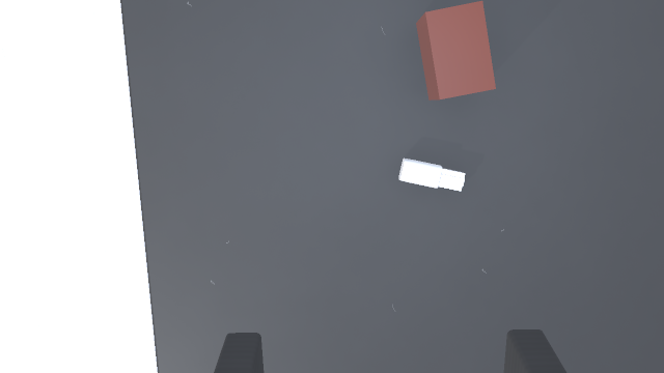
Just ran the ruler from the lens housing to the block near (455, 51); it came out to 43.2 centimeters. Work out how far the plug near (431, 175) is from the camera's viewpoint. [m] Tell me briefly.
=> The scene depth at the plug near (431, 175) is 0.488 m.
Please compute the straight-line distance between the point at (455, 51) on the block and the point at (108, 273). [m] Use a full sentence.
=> The straight-line distance between the point at (455, 51) on the block and the point at (108, 273) is 1.462 m.
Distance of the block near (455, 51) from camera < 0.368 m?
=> no
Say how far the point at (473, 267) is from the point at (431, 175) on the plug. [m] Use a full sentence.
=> From the point at (431, 175) on the plug to the point at (473, 267) it is 0.097 m.
